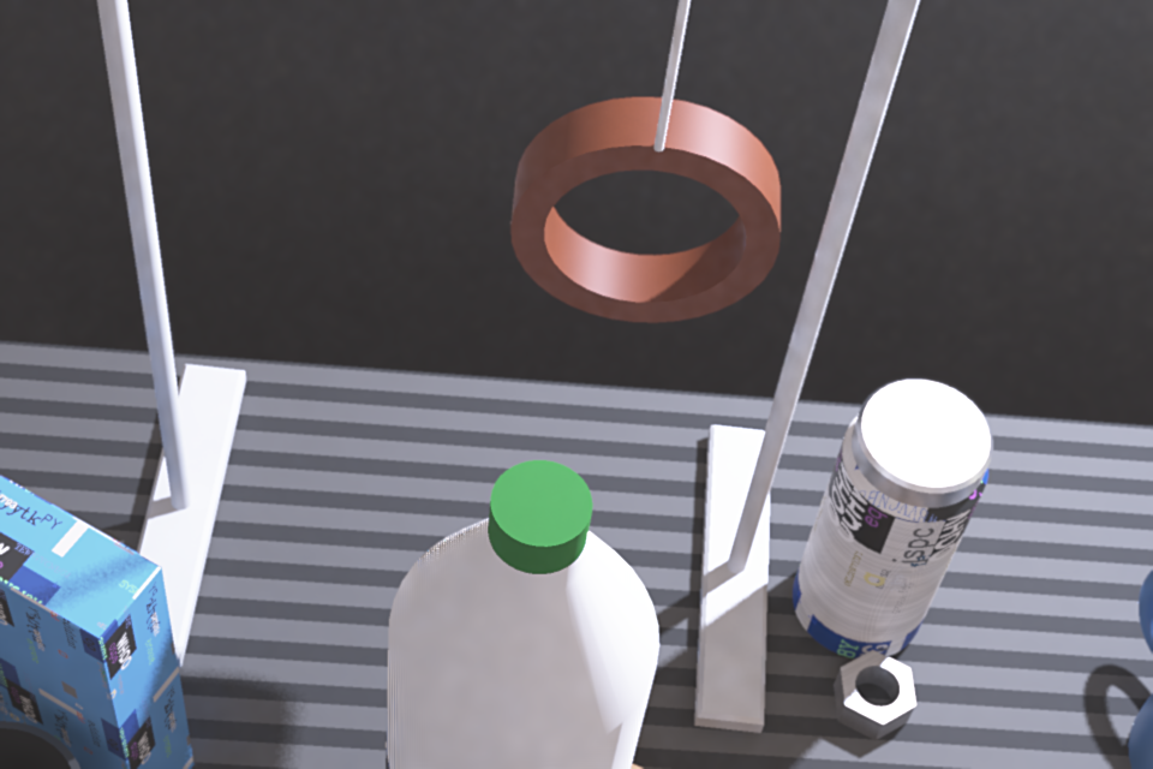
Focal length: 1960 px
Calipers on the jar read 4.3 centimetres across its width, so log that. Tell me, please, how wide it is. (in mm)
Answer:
43 millimetres
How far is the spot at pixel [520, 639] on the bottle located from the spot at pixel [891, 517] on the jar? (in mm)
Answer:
189 millimetres
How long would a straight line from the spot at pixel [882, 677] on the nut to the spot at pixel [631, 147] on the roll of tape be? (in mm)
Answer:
228 millimetres
